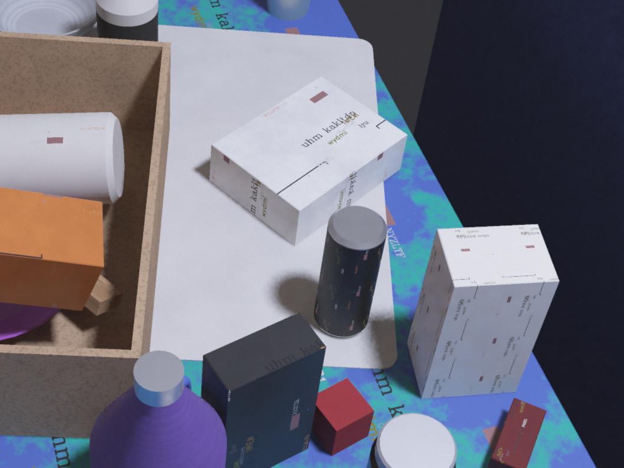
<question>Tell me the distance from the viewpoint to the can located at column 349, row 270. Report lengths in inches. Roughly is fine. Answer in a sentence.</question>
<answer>It's roughly 41 inches from the lens.</answer>
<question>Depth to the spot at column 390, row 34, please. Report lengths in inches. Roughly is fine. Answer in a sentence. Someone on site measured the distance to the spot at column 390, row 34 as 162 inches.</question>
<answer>The answer is 162 inches.</answer>
